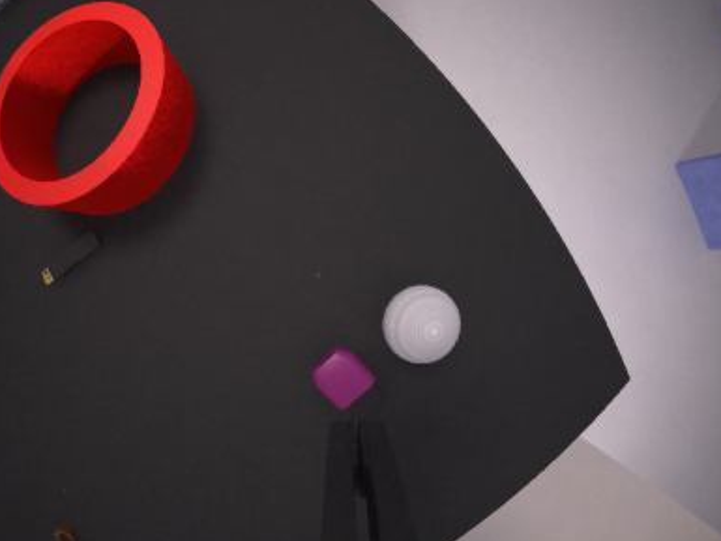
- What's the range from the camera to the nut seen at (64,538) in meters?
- 0.161 metres
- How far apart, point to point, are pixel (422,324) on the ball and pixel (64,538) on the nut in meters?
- 0.266 metres
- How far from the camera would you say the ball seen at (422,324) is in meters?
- 0.157 metres
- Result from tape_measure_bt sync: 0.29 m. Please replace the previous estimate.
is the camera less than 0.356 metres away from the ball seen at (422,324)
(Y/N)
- Y
